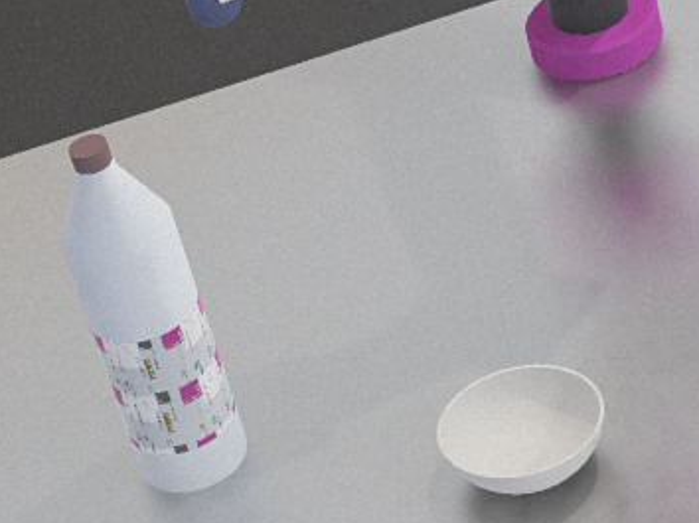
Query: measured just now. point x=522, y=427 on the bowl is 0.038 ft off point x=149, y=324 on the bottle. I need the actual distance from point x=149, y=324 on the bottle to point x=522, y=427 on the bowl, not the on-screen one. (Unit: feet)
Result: I think there's been a mix-up: it looks like 1 ft, not 0.038 ft.
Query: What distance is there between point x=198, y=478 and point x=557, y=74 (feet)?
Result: 1.9 ft
